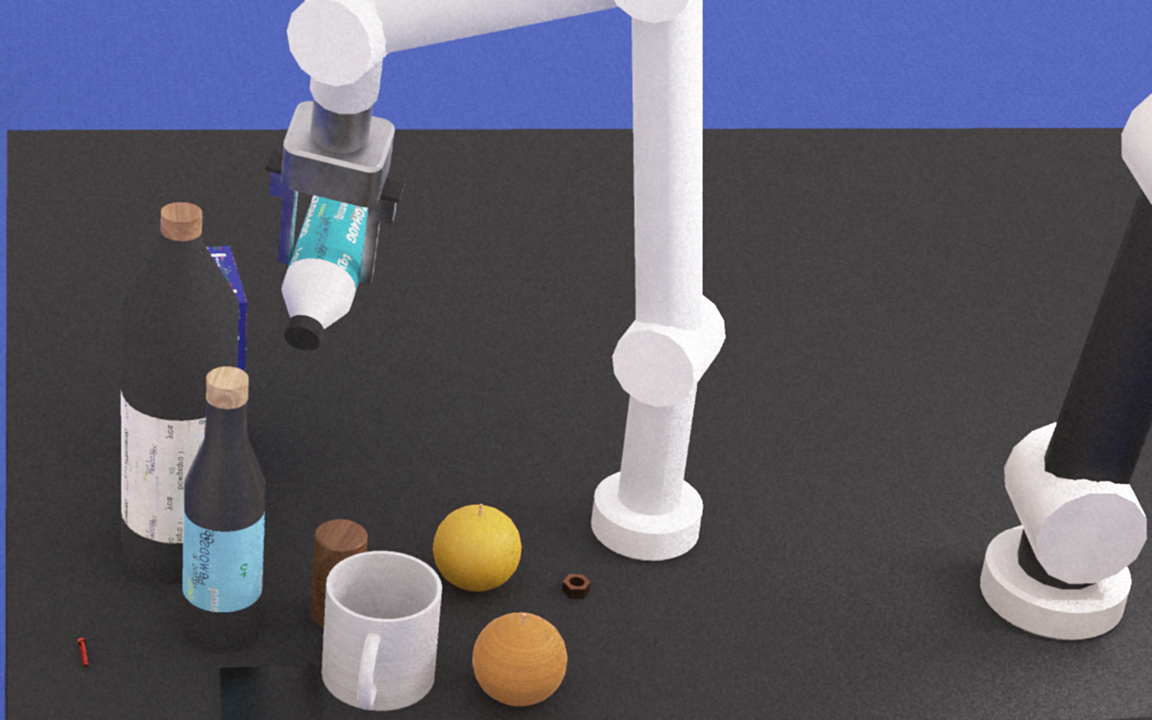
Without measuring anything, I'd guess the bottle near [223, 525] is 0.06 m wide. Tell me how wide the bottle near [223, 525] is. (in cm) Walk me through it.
Depth ≈ 185.9 cm
Edges: (183, 509), (263, 510)
Size in the image = sqrt((263 - 183)^2 + (510 - 509)^2) = 80 px
Focal length ≈ 2510 px
Actual size = depth * size in the image / focal length = 185.9 * 80 / 2510 = 5.9 cm
